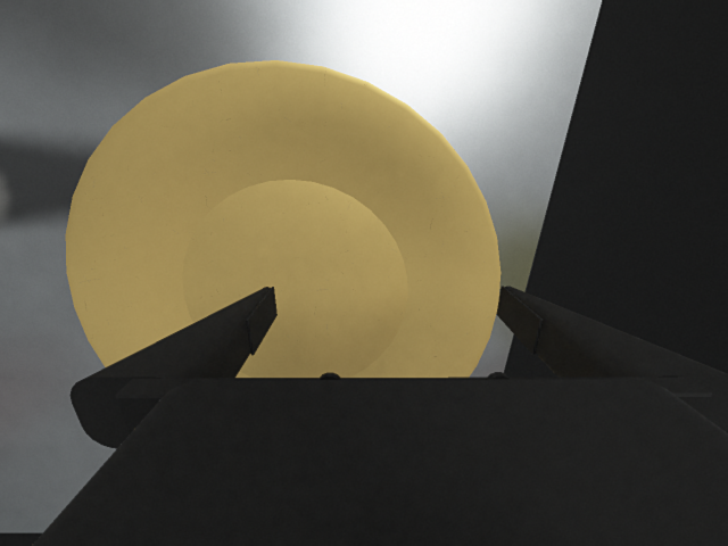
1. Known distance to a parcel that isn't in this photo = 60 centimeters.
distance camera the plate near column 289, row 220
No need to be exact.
About 19 centimeters.
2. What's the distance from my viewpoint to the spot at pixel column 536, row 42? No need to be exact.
About 17 centimeters.
